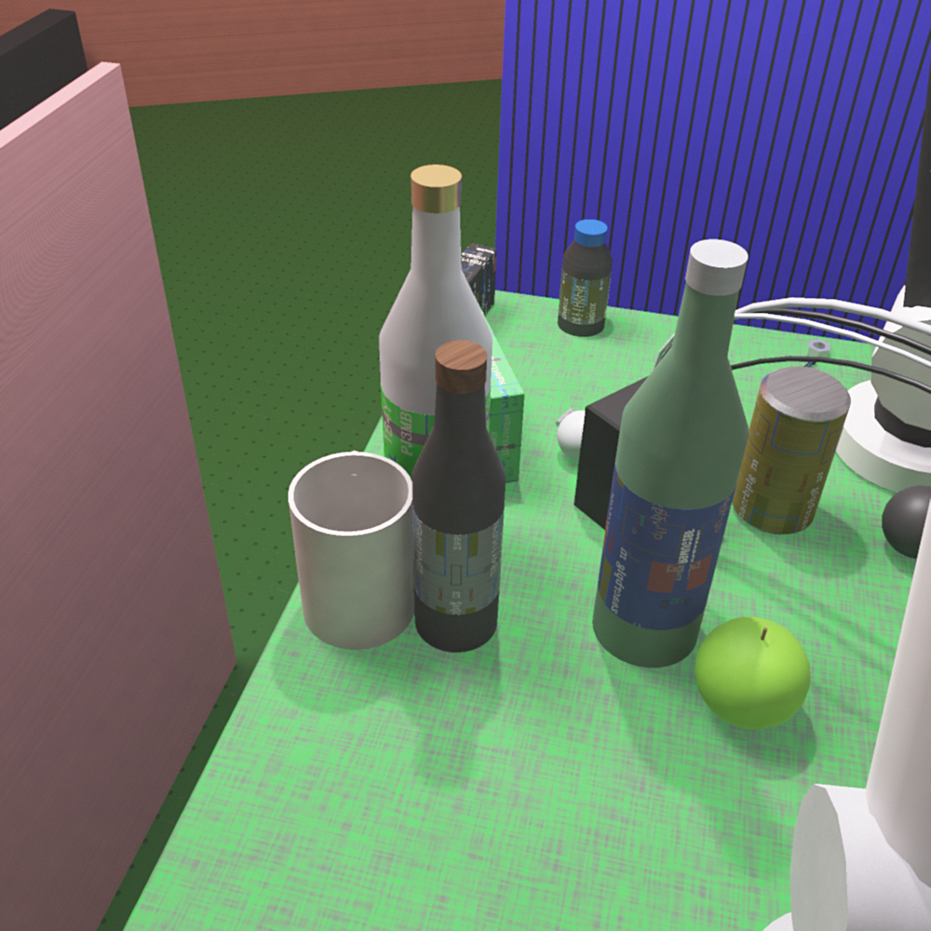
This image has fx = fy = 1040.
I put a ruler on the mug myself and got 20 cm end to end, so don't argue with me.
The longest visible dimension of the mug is 20 cm.
